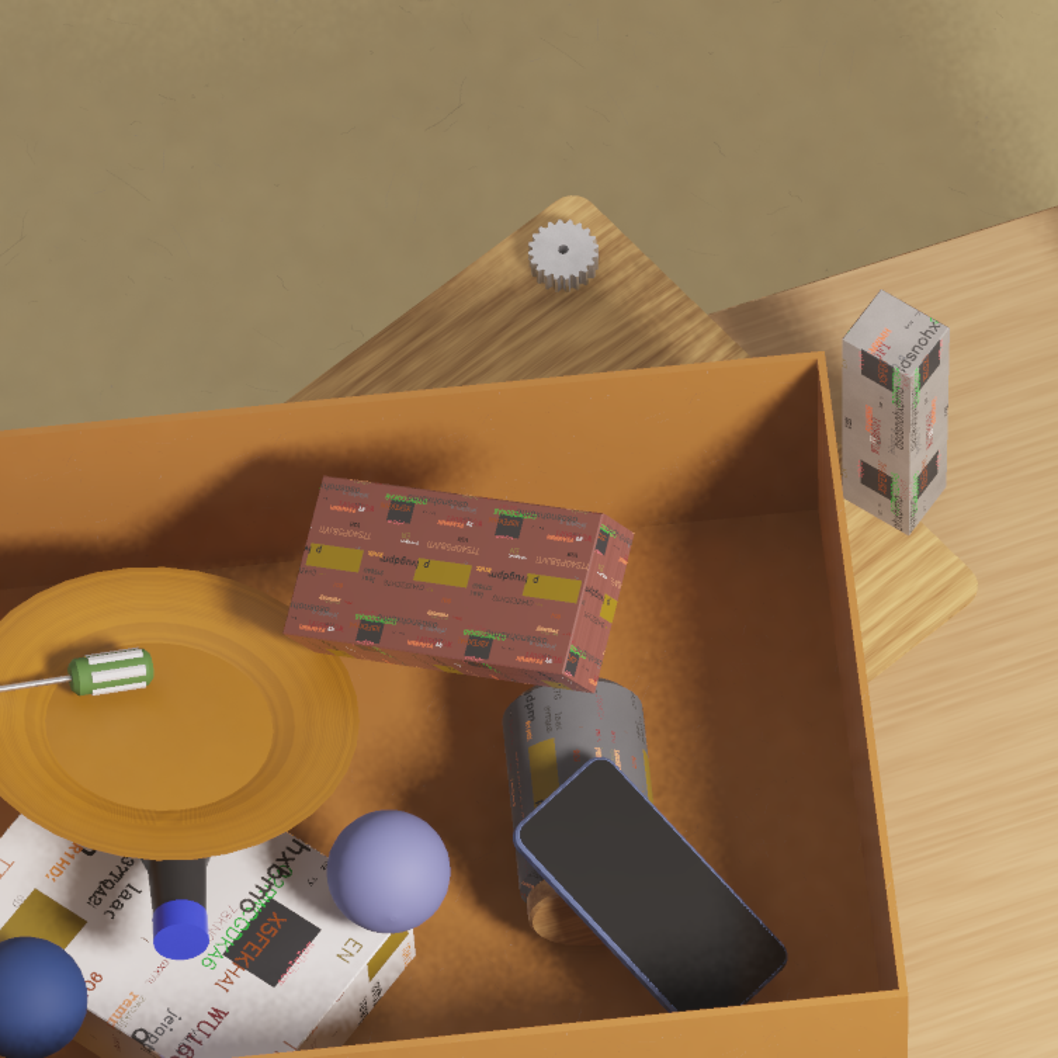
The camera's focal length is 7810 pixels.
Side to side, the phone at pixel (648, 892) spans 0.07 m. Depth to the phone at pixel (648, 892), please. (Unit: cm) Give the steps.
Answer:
True span = 7.0 cm (from the question)
Endpoints: (603, 940), (697, 853)
Span in the image = √((697 - 603)² + (940 - 853)²) = 128 px
Distance = focal length · true span / span in the image = 7810 · 7.0 / 128 = 427.1 cm
